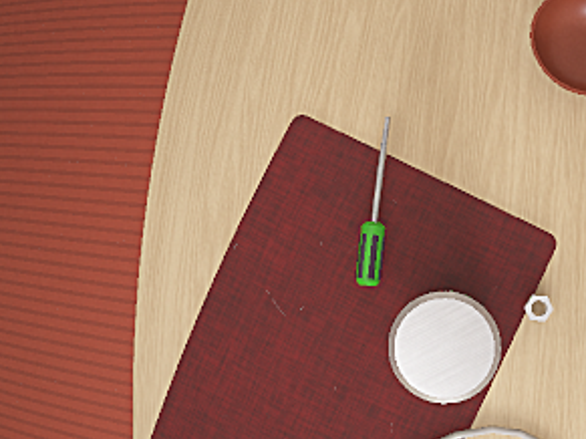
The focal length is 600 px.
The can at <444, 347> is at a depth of 0.327 m.
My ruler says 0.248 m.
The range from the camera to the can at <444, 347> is 0.248 m.
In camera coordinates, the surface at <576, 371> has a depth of 0.315 m.
